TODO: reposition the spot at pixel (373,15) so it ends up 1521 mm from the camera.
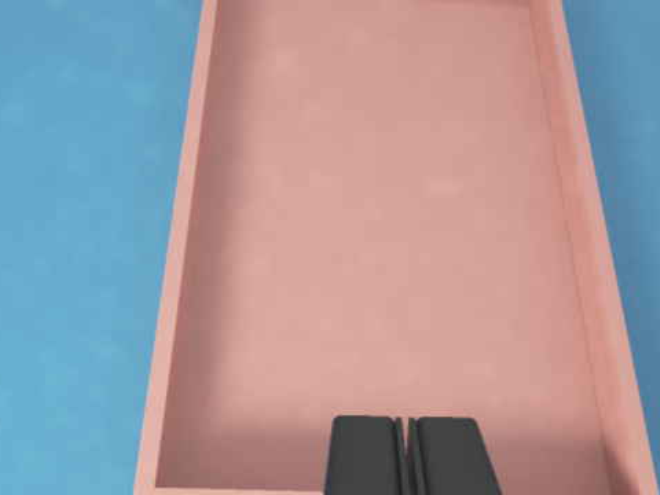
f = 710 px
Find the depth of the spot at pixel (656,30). 312 mm
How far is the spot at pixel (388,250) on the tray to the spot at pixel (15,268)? 127 mm
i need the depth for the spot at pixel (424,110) 279 mm
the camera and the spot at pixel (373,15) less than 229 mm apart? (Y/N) N
